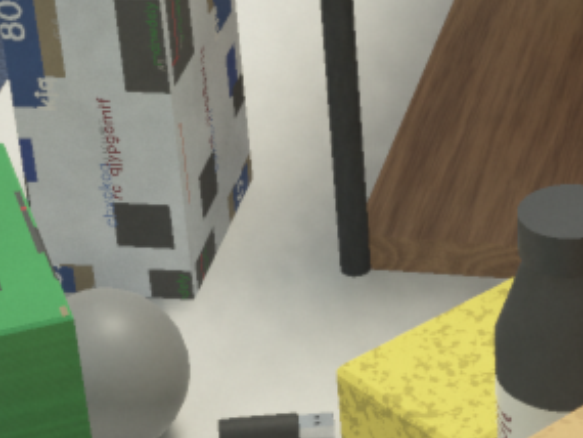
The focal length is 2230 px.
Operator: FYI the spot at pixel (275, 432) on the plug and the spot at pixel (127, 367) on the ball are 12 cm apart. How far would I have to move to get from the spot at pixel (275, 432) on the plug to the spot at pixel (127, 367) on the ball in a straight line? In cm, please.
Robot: 12 cm
